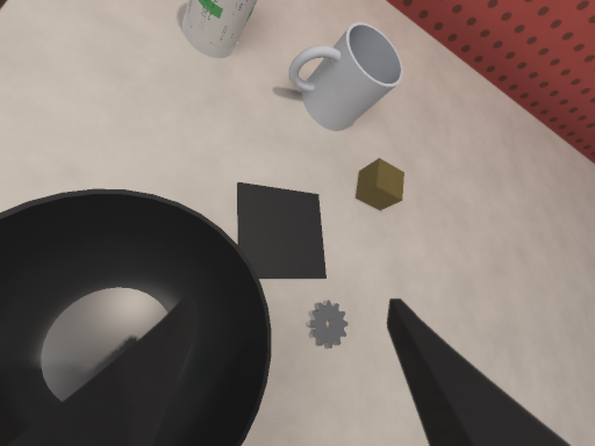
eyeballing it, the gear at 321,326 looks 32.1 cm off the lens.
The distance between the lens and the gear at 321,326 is 28.2 cm.
